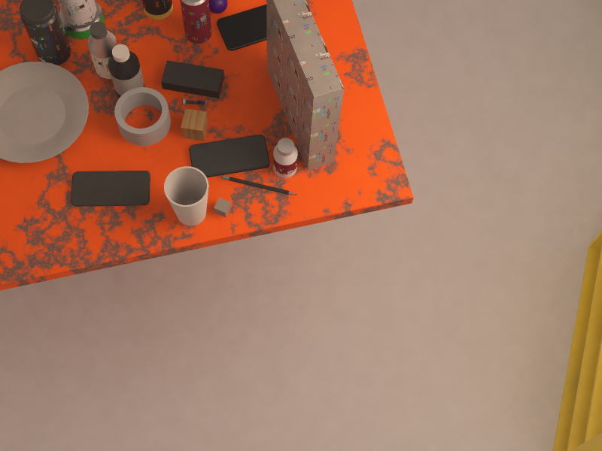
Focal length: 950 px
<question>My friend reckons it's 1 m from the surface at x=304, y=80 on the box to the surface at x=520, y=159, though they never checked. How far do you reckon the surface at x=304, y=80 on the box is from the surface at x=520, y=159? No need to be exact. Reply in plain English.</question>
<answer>Estimated: 1.3 m.</answer>
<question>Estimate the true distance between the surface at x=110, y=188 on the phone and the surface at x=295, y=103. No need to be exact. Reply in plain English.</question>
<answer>Around 0.4 m, point to point.</answer>
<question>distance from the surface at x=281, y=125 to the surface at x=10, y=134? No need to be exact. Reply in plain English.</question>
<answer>Around 0.5 m, point to point.</answer>
